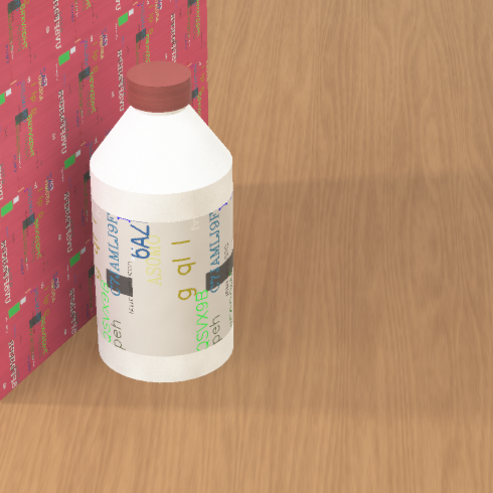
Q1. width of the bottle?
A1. About 6.6cm.

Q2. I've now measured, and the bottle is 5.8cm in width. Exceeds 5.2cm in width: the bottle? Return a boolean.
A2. True

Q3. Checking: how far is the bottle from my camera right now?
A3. About 70cm.

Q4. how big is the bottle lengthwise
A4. About 13.6cm.

